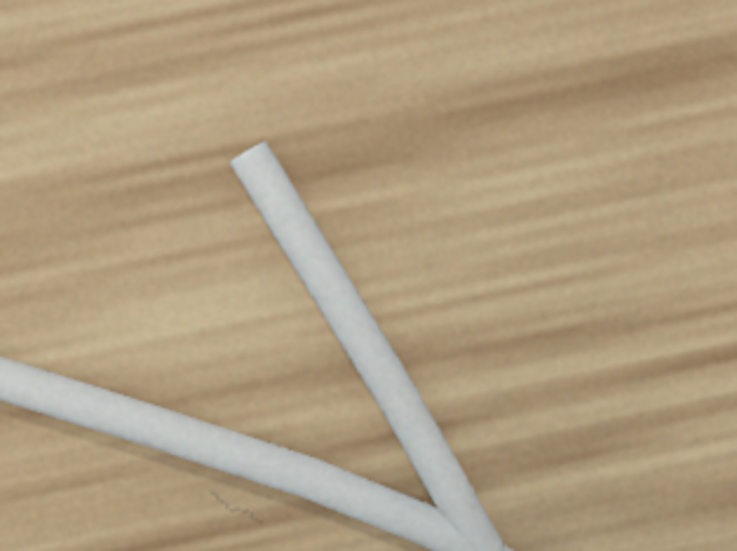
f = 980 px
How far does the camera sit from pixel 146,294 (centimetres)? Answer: 15.7 cm
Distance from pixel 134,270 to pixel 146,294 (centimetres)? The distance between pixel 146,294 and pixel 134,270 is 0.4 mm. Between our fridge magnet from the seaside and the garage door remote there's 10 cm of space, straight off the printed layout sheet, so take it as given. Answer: 0.4 mm can't be right. It looks like about 0.4 cm.
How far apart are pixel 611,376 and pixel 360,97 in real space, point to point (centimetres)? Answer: 6.1 cm
